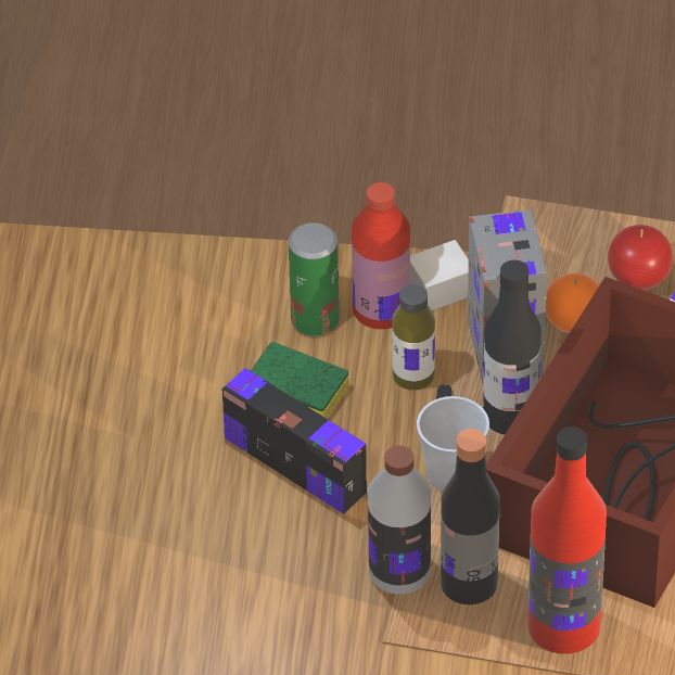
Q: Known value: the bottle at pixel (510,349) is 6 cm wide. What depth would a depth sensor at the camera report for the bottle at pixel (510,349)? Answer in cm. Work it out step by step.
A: Actual size = 6.0 cm (given)
Endpoints: (484, 347), (539, 348)
Size in the image = √((539 - 484)² + (348 - 347)²) = 55 px
Focal length ≈ 4360 px
Depth = focal length · actual size / size in the image = 4360 · 6.0 / 55 = 475.6 cm
